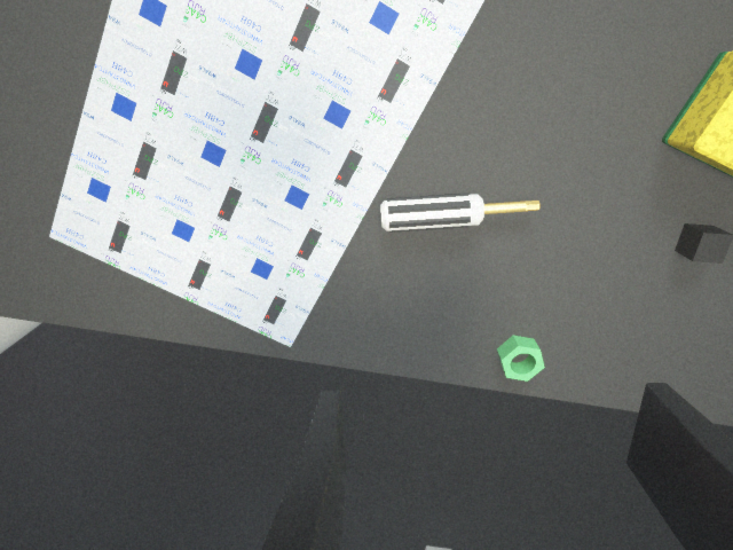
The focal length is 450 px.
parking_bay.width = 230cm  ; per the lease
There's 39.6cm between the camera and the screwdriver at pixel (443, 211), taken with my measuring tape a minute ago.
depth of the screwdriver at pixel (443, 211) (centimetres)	39.6
